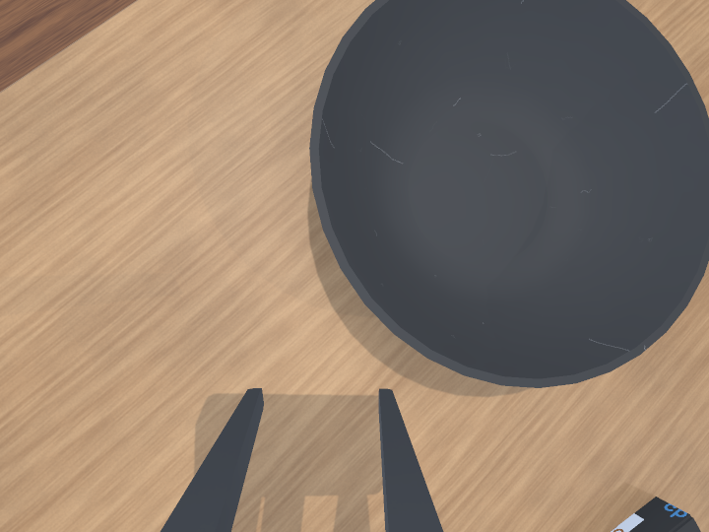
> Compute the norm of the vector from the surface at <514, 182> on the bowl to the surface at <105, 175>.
about 172 mm
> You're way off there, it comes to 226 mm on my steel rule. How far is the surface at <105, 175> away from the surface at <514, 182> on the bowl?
226 mm
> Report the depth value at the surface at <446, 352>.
about 179 mm
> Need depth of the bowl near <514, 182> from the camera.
about 243 mm
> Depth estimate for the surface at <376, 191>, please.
about 222 mm
